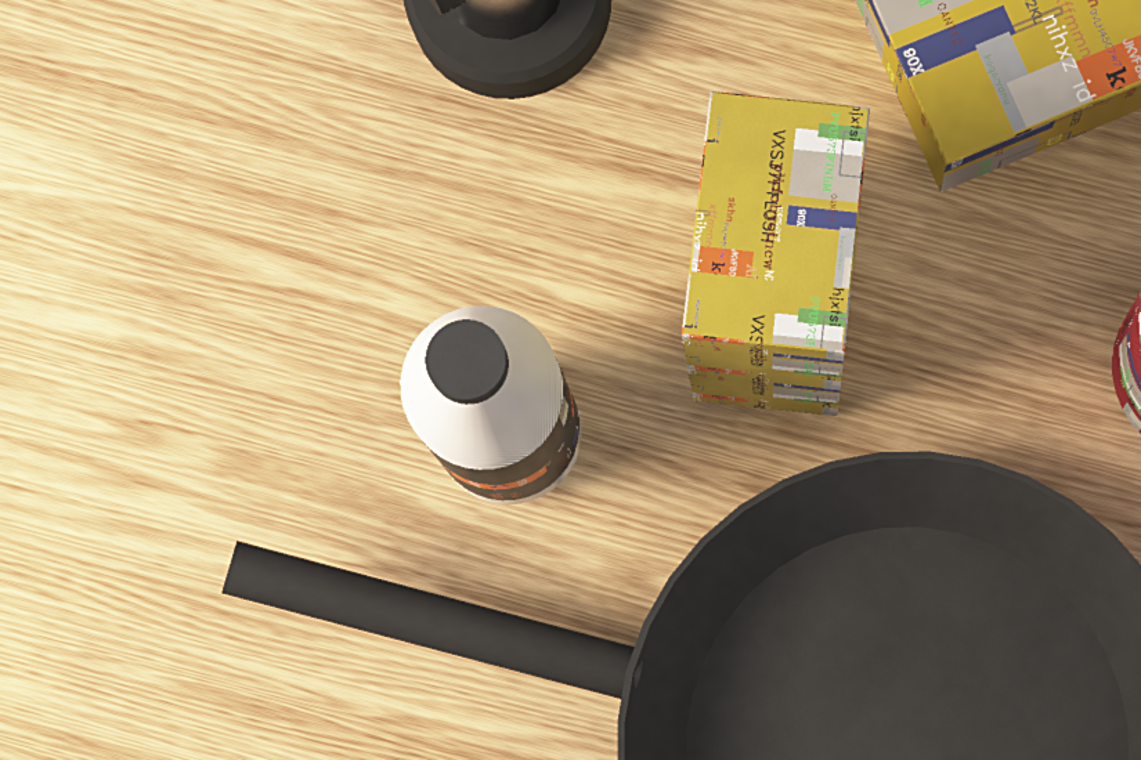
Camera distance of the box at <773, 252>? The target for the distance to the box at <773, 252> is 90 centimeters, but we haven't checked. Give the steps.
Actual span ≈ 6.1 cm
Opposite edges: (694, 245), (852, 261)
Apparent span = √((852 − 694)² + (261 − 245)²) = 159 px
Focal length ≈ 3170 px
Depth = focal length × actual span / apparent span = 3170 × 6.1 / 159 = 121.6 cm
